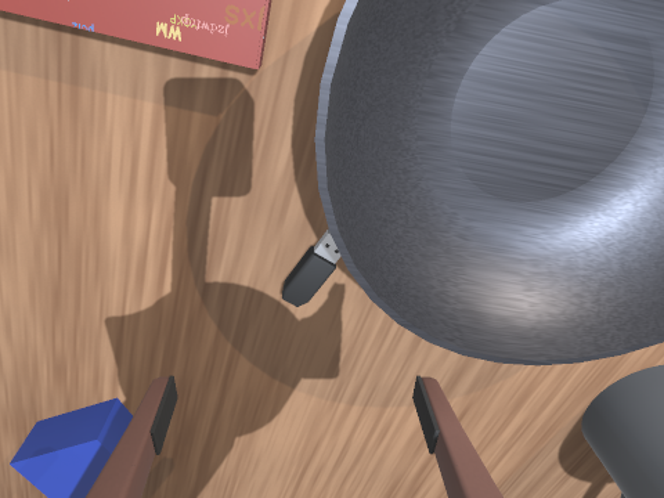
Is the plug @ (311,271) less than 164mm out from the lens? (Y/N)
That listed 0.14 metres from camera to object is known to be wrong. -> N.
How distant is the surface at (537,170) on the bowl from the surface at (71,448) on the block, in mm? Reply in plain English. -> Going straight from the surface at (71,448) on the block to the surface at (537,170) on the bowl covers 275mm.
